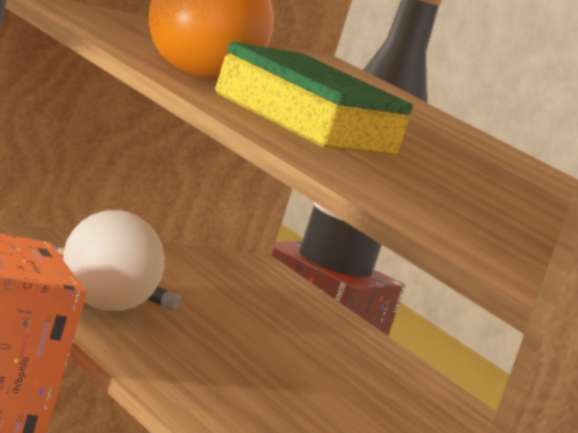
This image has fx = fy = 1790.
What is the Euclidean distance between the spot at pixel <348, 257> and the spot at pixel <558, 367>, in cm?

68.4

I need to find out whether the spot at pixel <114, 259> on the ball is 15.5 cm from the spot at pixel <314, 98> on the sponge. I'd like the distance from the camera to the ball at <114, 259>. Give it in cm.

97.7

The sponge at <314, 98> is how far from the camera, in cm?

87.6

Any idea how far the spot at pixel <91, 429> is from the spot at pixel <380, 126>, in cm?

41.2

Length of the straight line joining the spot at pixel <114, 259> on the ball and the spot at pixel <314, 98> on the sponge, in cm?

16.8

